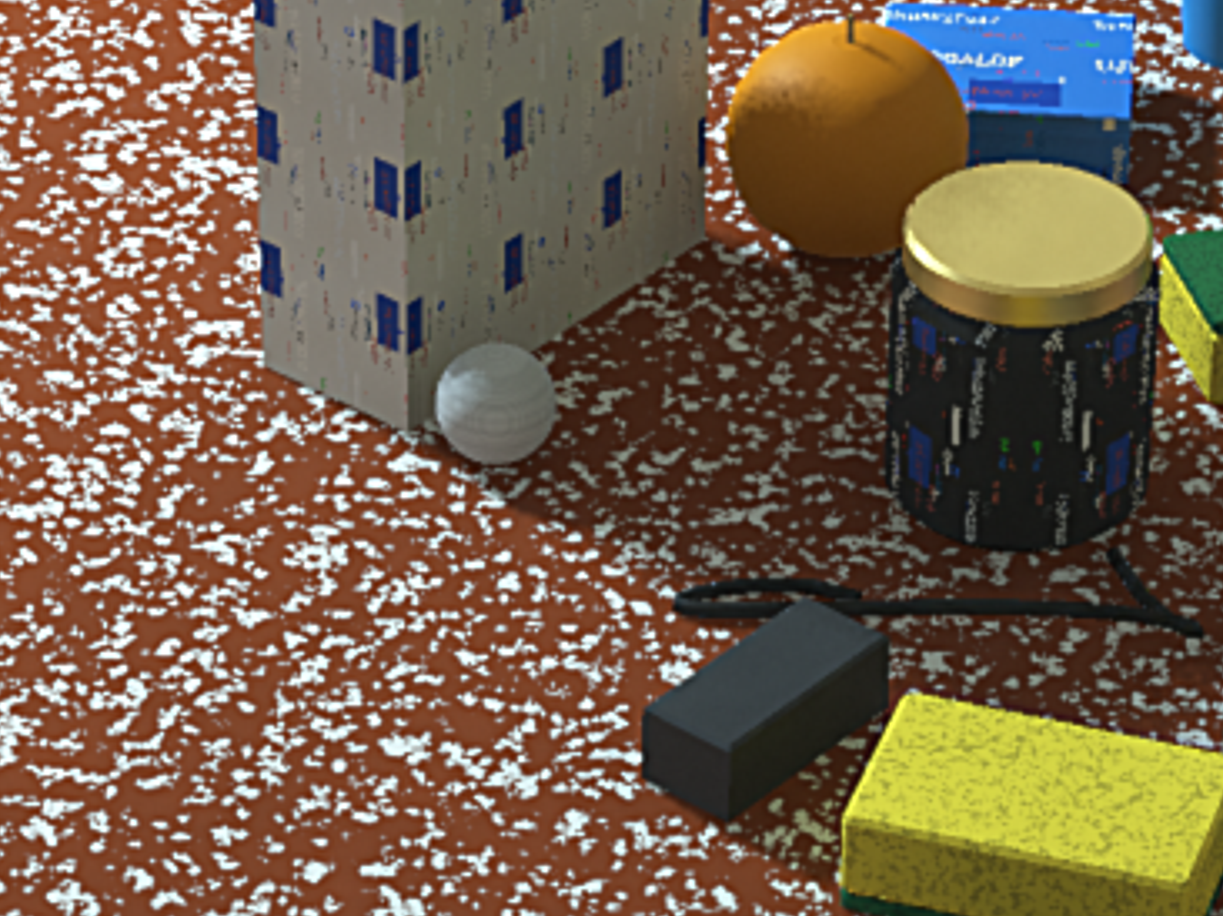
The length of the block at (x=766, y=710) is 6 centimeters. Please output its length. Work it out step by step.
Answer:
Real span = 6.0 cm, as given
No estimate is needed, so the answer is 6.0 cm.
